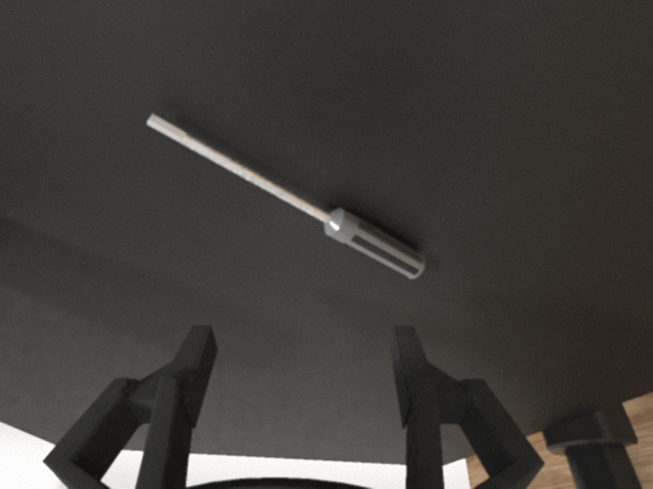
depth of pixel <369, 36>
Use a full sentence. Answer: The distance between the lens and pixel <369, 36> is 93 millimetres.
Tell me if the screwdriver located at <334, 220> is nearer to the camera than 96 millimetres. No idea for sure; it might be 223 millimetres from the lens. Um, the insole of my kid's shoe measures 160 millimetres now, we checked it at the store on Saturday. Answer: no
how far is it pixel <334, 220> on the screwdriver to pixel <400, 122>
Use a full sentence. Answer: In the real scene, pixel <334, 220> on the screwdriver and pixel <400, 122> are separated by 41 millimetres, point to point.
